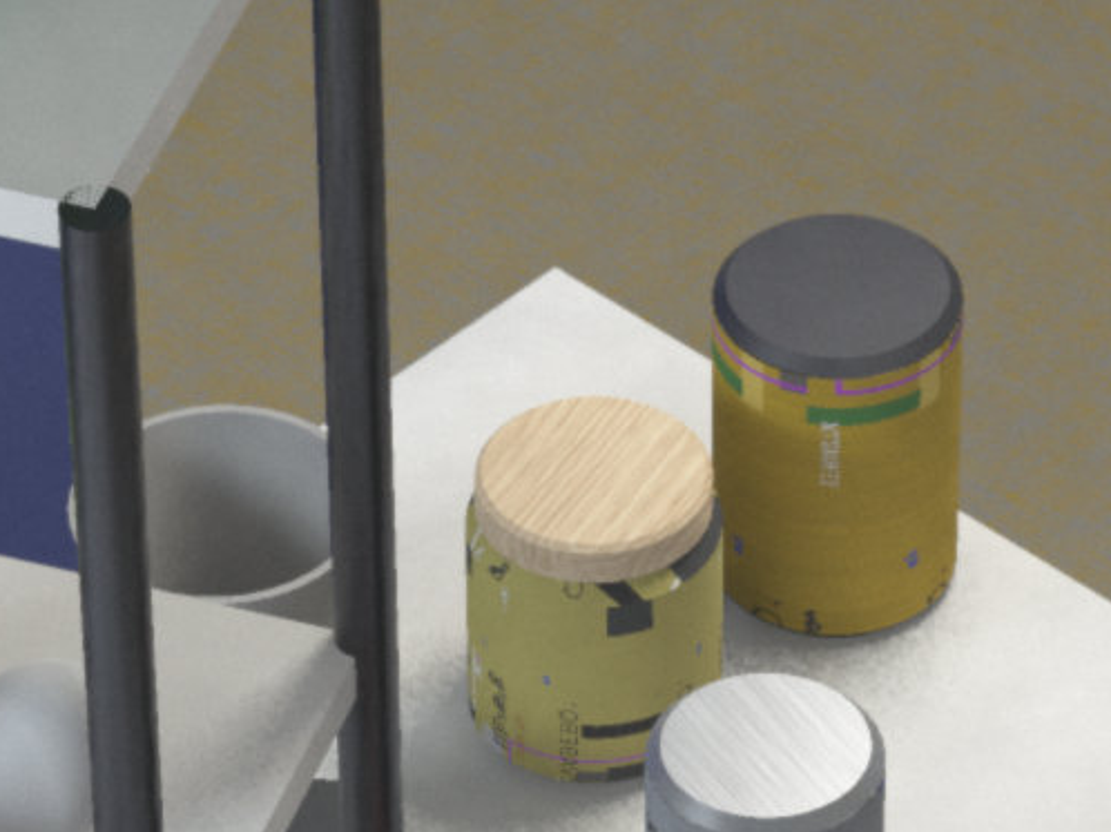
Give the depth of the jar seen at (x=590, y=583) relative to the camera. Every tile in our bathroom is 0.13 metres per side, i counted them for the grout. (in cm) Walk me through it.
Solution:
True size ≈ 11.2 cm
Opposite edges: (593, 398), (593, 781)
Apparent size = 781 - 398 = 383 px
Focal length ≈ 8800 px
Distance from the camera = focal length * true size / apparent size = 8800 * 11.2 / 383 = 257.3 cm
